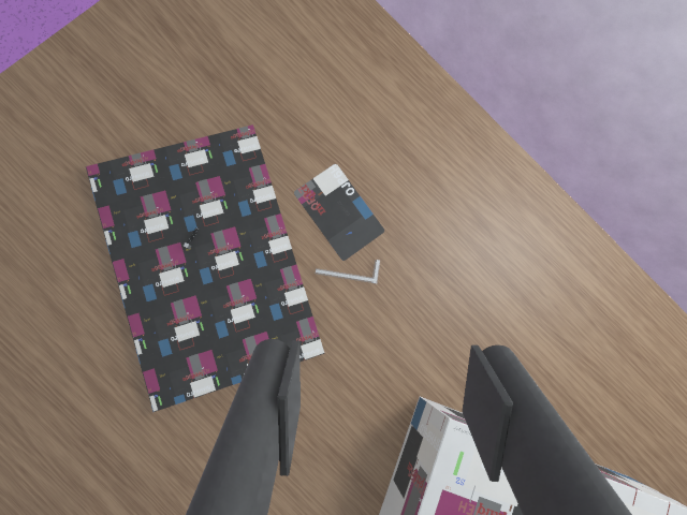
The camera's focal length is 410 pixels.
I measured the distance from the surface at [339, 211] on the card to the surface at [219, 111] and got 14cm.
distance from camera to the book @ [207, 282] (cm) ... 33.4
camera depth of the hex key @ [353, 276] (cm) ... 35.6
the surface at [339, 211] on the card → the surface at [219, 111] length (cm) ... 14
